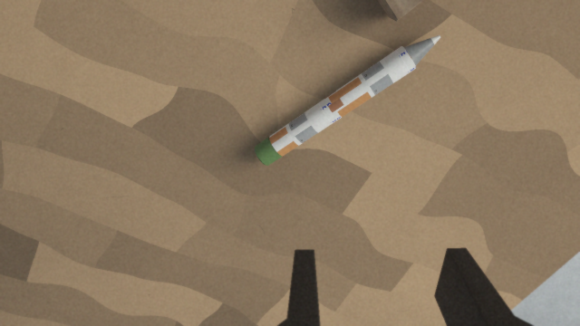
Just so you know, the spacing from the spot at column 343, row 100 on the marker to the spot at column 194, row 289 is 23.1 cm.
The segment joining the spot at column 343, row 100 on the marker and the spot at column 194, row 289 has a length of 23.1 cm.
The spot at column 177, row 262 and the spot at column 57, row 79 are 17.8 cm apart.
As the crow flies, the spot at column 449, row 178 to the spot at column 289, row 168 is 12.9 cm.
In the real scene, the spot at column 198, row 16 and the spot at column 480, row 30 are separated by 18.5 cm, point to point.
